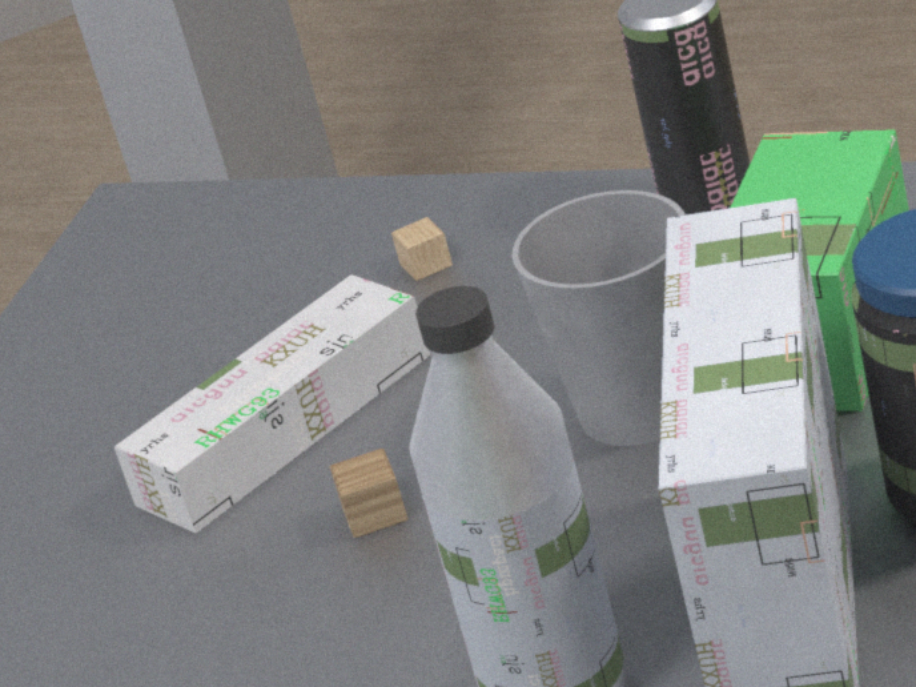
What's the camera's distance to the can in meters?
1.54 m.
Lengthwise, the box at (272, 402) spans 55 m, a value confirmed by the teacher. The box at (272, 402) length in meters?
55 m can't be right. It looks like about 0.18 m.
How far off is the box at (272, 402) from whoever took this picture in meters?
1.48 m.
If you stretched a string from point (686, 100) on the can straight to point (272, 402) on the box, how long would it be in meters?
0.27 m.
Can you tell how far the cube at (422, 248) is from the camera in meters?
1.61 m.
